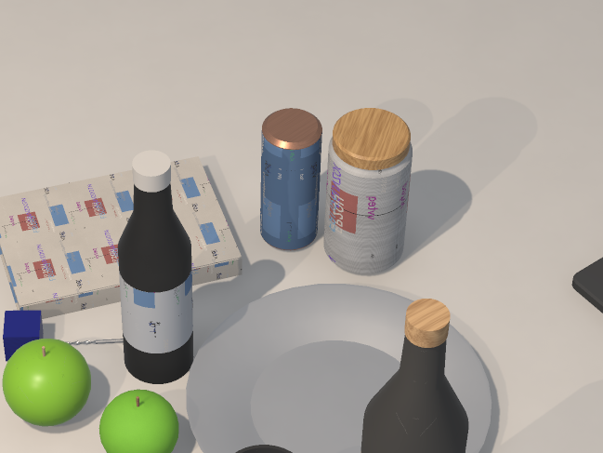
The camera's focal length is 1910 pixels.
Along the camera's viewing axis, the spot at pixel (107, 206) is 175 cm out.
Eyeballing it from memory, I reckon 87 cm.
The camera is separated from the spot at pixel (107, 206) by 175 cm.
